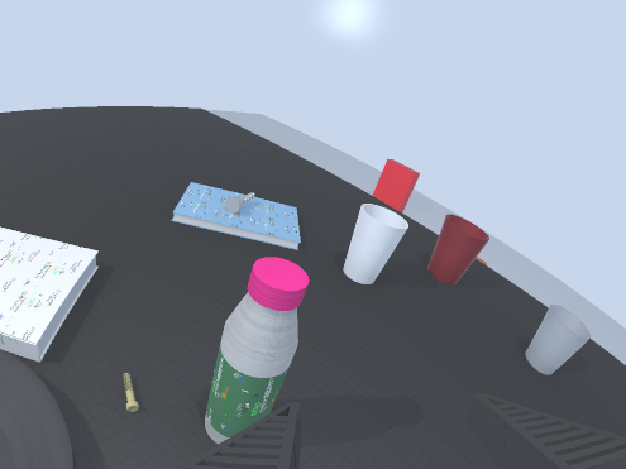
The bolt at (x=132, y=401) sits 227 mm from the camera.
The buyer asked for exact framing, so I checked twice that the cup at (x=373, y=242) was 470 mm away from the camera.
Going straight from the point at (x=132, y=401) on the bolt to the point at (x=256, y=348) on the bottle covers 122 mm.
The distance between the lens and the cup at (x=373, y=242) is 470 mm.
